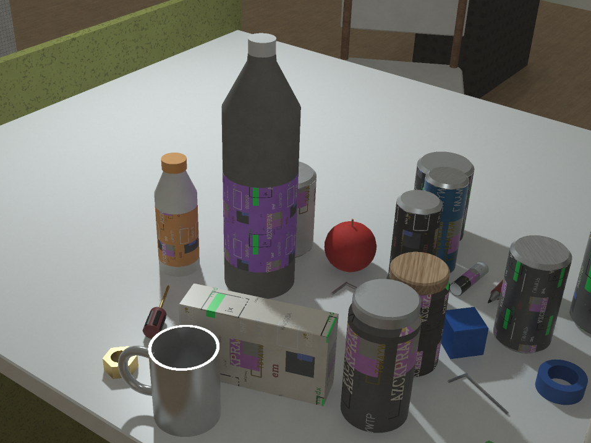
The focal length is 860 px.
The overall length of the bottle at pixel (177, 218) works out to 6.3 inches.
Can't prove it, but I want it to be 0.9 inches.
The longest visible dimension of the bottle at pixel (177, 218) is 6.3 inches.
